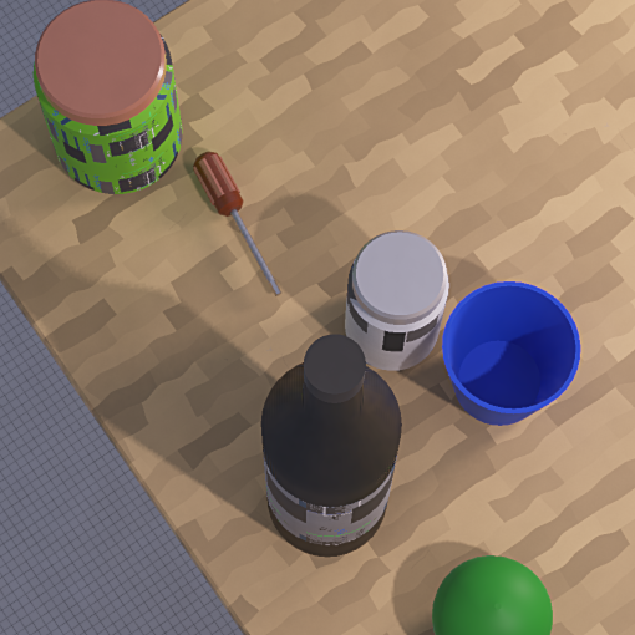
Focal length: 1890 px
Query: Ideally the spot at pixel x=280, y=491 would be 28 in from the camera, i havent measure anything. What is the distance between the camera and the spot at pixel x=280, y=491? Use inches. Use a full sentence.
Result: The spot at pixel x=280, y=491 is at a depth of 42 in.
